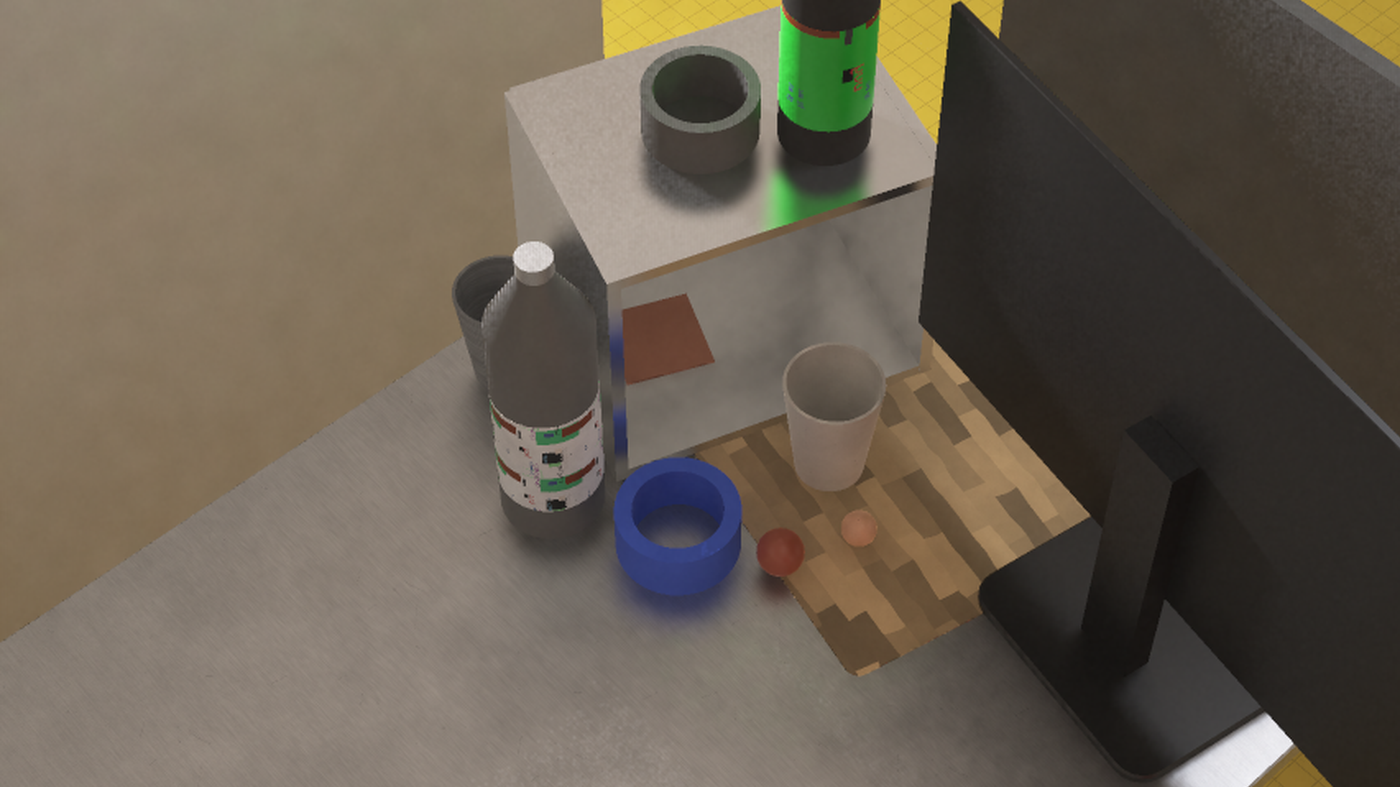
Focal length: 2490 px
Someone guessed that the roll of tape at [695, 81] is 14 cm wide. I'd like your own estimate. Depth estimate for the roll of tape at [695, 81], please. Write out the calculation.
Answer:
Actual span ≈ 9.3 cm
Opposite edges: (641, 110), (759, 110)
Span in pixels = 759 − 641 = 118 px
Distance = focal length × actual span / span in pixels = 2490 × 9.3 / 118 = 196.2 cm
